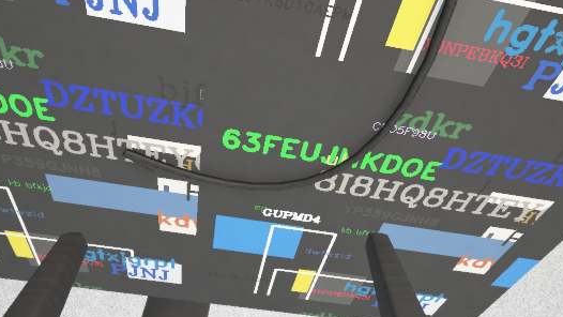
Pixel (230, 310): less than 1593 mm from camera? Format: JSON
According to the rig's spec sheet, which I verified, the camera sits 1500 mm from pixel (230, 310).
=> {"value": true}
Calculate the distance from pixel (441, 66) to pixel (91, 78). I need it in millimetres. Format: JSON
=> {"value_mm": 139}
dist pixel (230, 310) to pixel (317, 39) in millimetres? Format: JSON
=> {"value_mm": 1520}
